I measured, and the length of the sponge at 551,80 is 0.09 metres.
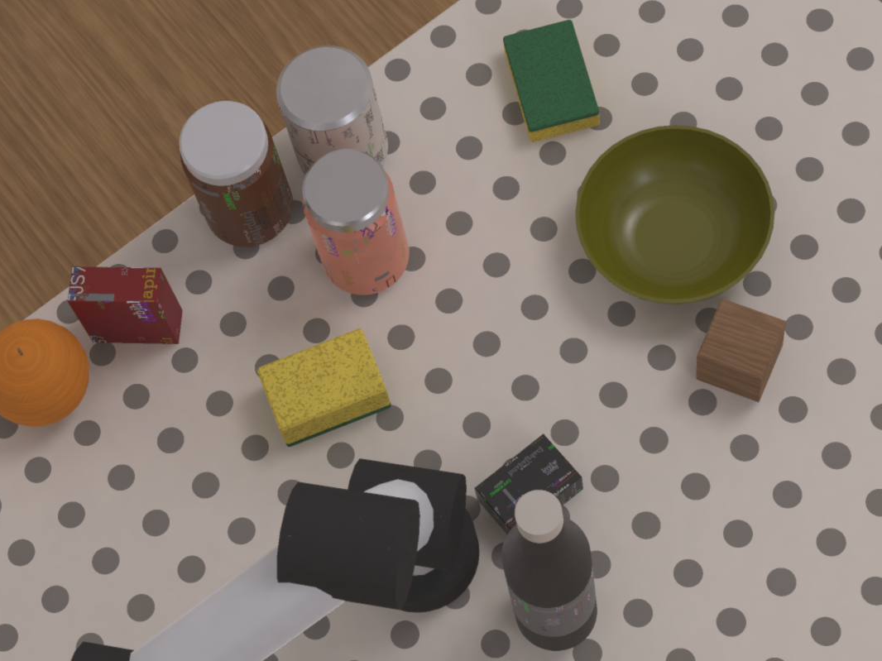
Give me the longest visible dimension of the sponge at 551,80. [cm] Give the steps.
Actual size = 9.0 cm (from the question)
So the length is 9.0 cm.
